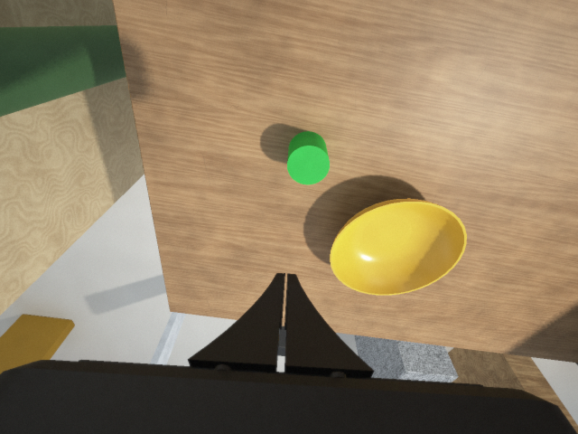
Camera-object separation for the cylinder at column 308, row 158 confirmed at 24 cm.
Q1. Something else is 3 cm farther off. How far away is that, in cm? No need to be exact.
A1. 27 cm

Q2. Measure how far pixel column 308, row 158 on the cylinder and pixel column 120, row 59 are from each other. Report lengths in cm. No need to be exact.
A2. Approximately 40 cm

